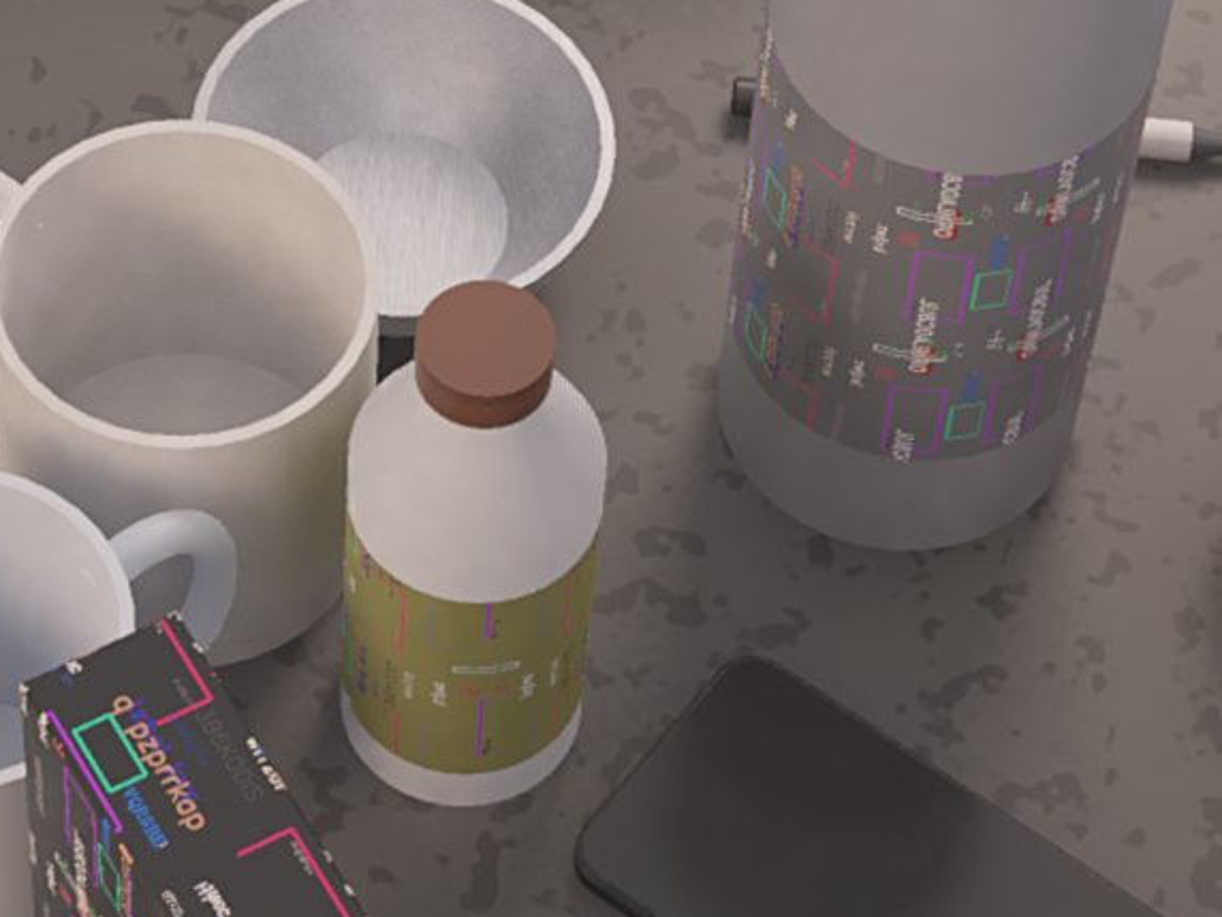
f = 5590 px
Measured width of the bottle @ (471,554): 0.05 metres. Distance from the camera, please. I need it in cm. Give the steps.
True span = 5.0 cm (your figure)
Endpoints: (347, 536), (596, 549)
Span in the image = sqrt((596 - 347)**2 + (549 - 536)**2) = 249 px
Depth = focal length * true span / span in the image = 5590 * 5.0 / 249 = 112.2 cm
